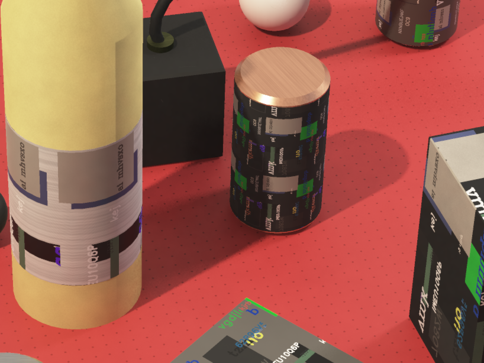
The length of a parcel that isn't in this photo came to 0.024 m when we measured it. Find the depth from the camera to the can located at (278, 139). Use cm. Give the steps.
Physical size ≈ 13.3 cm
Edges: (271, 233), (284, 47)
Apparent size = sqrt((284 - 271)^2 + (233 - 47)^2) = 186 px
Focal length ≈ 2190 px
Depth = focal length * physical size / apparent size = 2190 * 13.3 / 186 = 156.6 cm
